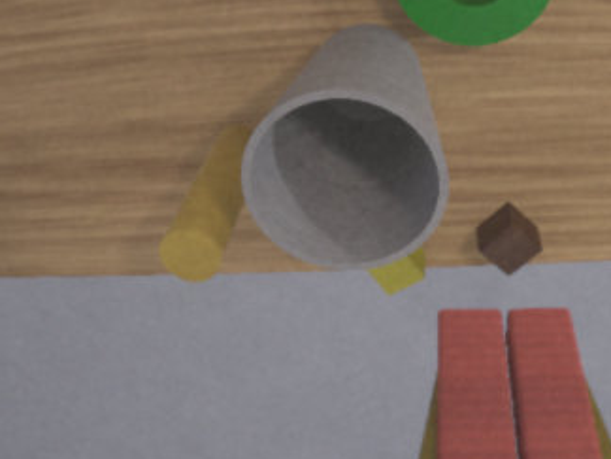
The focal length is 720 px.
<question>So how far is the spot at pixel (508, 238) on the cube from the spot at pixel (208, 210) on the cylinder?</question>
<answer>5.5 inches.</answer>
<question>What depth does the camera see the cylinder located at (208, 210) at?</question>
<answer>10.9 inches.</answer>
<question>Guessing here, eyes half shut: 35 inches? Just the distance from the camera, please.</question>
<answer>10.9 inches.</answer>
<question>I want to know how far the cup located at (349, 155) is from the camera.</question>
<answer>11.7 inches.</answer>
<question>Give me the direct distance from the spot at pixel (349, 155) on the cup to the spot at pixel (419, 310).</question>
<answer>47.4 inches.</answer>
